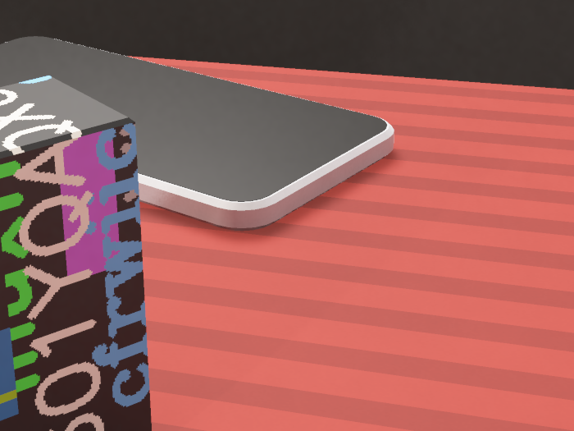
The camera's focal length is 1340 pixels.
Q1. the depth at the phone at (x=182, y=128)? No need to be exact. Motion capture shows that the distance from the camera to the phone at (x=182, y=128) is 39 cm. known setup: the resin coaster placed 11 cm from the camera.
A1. 39 cm

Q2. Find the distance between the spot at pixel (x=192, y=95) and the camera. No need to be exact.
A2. 42 cm

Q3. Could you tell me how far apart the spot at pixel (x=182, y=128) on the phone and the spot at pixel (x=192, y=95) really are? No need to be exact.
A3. 3 cm

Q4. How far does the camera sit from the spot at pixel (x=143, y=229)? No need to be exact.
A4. 35 cm

